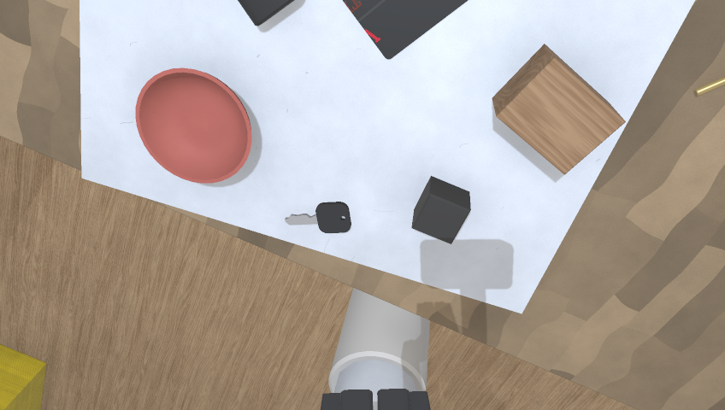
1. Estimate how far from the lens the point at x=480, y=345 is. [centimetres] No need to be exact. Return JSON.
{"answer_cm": 151}
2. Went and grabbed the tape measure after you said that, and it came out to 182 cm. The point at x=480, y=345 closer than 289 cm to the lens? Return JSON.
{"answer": true}
